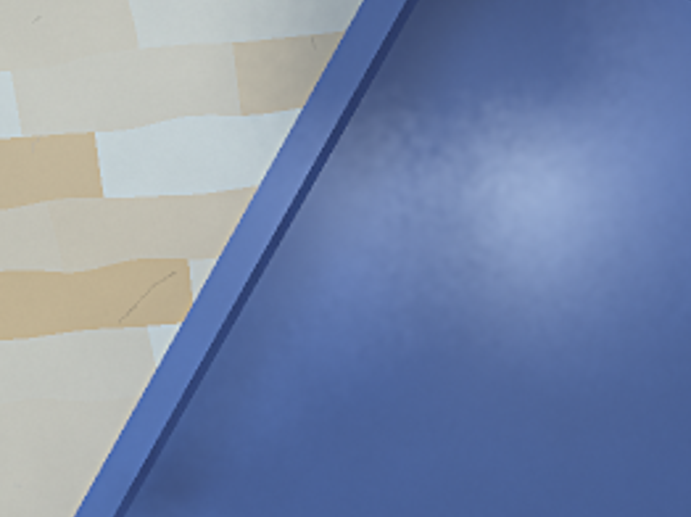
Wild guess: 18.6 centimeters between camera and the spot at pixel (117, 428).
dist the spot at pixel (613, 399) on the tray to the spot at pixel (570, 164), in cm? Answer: roughly 5.6 centimeters
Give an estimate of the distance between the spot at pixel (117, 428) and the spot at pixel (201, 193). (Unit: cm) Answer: I'd say 6.2 centimeters.
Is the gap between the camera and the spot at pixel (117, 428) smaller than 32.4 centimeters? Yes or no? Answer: yes
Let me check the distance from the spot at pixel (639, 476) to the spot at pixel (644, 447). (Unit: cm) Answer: It's about 0.7 centimeters.
